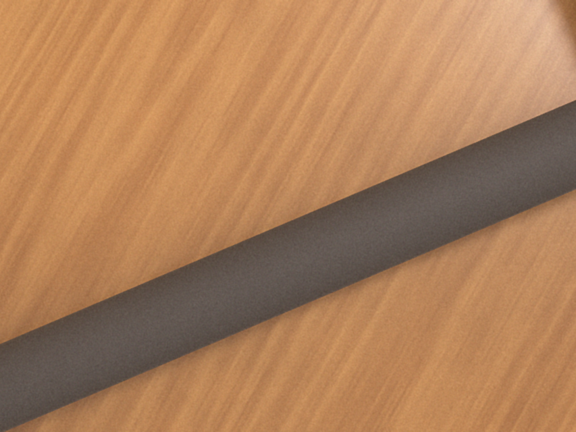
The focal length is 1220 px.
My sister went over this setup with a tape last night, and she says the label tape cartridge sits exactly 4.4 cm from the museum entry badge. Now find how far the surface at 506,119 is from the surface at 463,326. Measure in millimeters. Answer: Around 66 millimetres, point to point.
